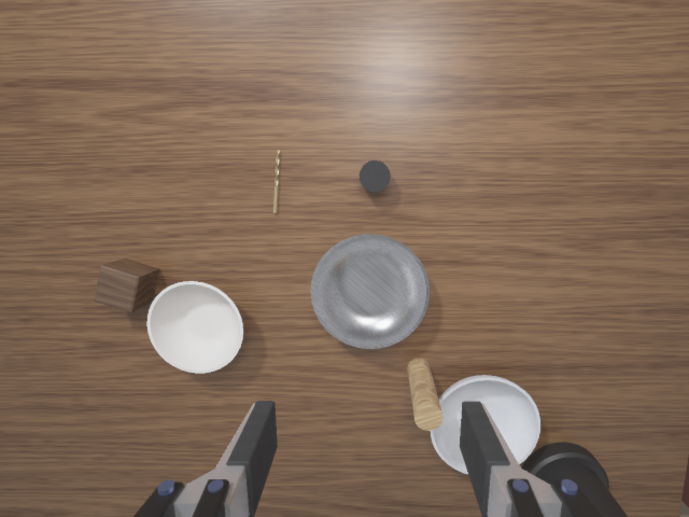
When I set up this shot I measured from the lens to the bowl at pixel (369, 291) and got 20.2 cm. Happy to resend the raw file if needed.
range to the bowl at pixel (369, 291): 20.2 cm
